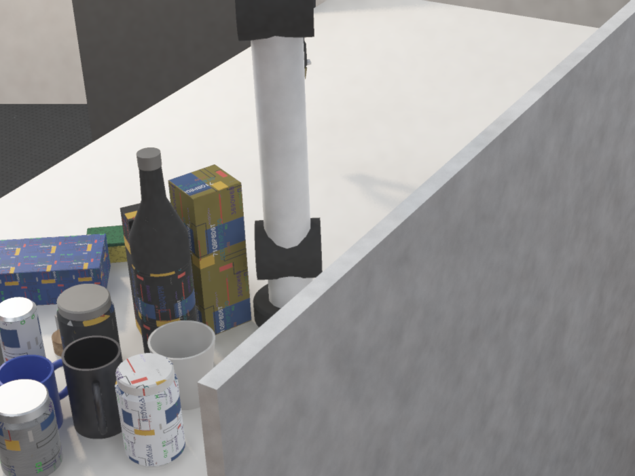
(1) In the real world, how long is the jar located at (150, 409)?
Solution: 13 cm
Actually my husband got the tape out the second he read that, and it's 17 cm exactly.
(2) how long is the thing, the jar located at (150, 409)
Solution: 17 cm
